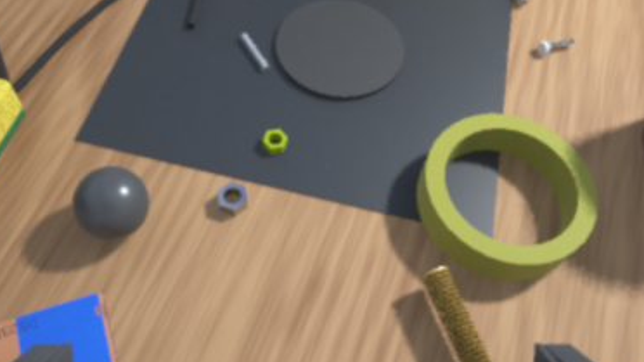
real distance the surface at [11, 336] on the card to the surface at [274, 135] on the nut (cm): 17.9
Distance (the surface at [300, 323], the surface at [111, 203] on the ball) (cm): 11.5
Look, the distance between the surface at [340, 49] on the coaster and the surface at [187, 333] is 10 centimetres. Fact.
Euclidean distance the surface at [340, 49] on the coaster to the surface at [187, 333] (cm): 10
